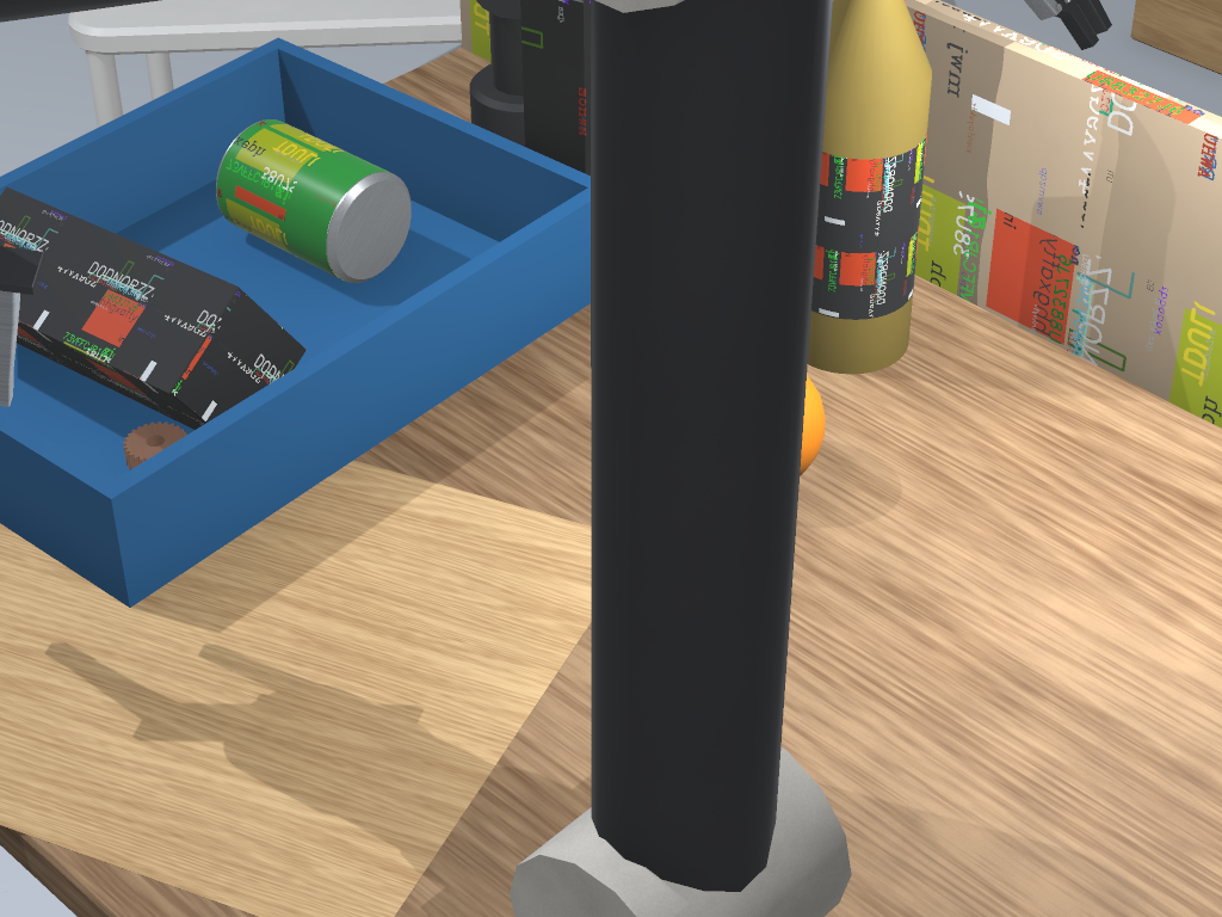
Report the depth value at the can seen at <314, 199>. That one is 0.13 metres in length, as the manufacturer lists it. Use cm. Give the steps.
True size = 13.0 cm (from the question)
Endpoints: (225, 155), (402, 244)
Size in the image = sqrt((402 - 225)**2 + (244 - 155)**2) = 198 px
Focal length ~ 2380 px
Depth = focal length * true size / size in the image = 2380 * 13.0 / 198 = 156.3 cm
